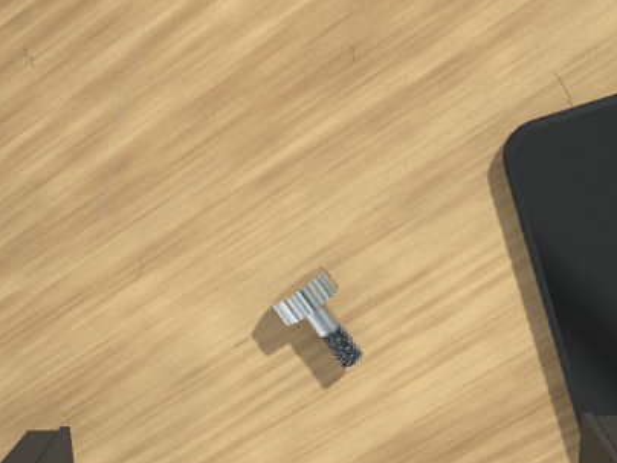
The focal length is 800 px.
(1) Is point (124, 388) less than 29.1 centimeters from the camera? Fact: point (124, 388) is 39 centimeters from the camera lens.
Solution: No
